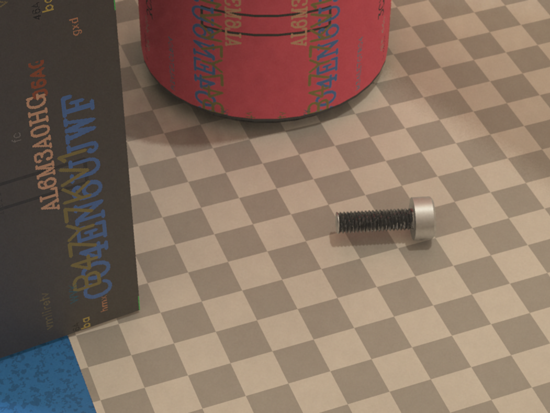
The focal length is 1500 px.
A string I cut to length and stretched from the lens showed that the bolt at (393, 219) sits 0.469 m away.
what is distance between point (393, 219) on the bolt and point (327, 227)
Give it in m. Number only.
0.023
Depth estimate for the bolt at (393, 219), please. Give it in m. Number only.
0.469
